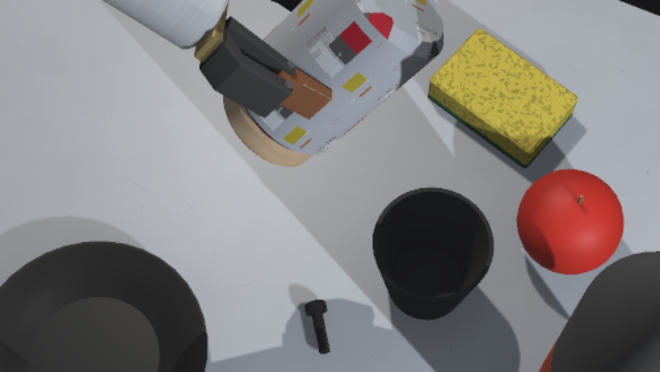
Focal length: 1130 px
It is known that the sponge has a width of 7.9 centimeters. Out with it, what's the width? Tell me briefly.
From what you told me, 7.9 centimeters.
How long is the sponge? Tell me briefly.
11.7 centimeters end to end.
